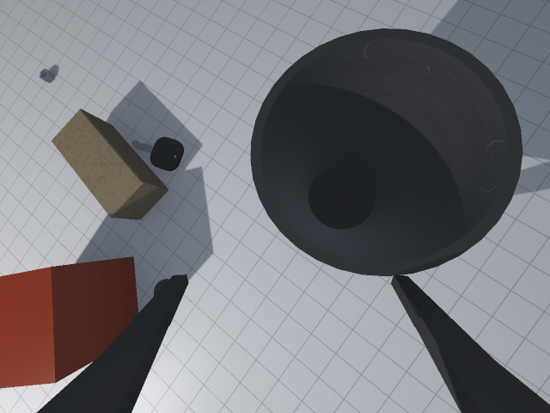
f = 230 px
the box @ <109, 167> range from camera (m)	0.156
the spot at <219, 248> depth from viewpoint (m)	0.165
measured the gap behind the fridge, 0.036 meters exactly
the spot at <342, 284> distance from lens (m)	0.148
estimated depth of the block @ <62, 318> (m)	0.122
